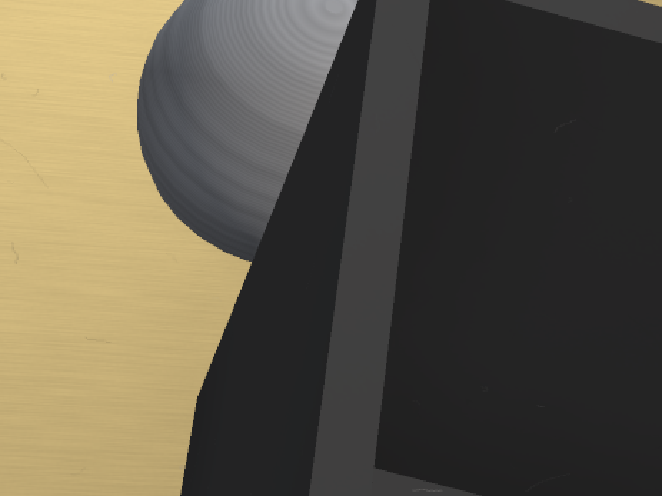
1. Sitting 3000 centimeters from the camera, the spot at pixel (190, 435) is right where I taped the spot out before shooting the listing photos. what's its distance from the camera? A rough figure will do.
I think there's been a mix-up: it looks like 52 centimeters, not 3000 centimeters.
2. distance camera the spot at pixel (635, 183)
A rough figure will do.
46 centimeters.
